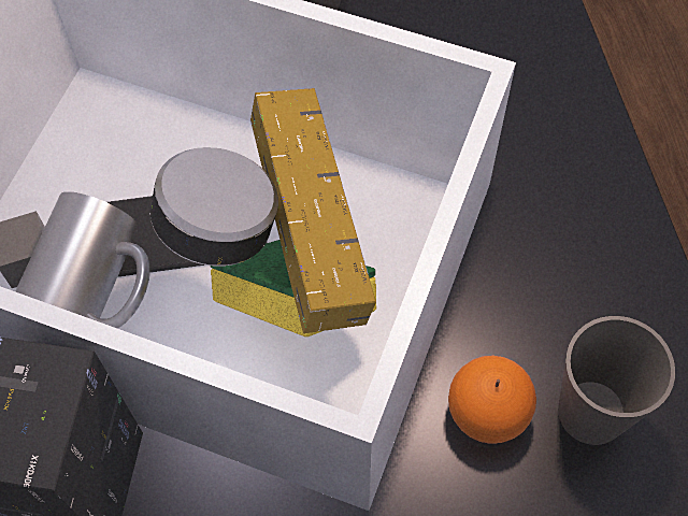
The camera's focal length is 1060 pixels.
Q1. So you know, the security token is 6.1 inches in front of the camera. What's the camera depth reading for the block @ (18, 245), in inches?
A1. 33.2 inches

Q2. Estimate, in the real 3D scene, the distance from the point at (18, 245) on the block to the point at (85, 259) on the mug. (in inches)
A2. 3.2 inches

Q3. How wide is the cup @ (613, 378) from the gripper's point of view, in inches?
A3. 2.9 inches

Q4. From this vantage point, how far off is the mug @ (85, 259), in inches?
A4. 31.3 inches

